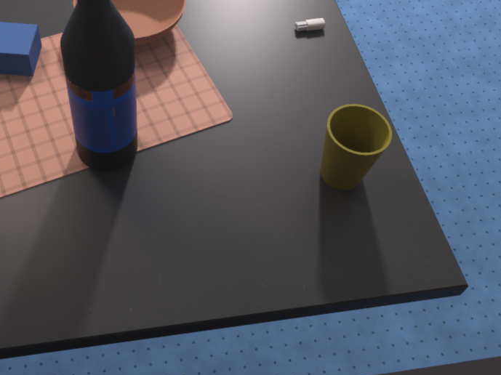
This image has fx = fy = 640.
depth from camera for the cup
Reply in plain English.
It's roughly 75.8 centimeters from the lens.
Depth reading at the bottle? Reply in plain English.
62.6 centimeters.
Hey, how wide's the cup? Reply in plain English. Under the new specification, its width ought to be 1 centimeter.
Looks like 7.1 centimeters.
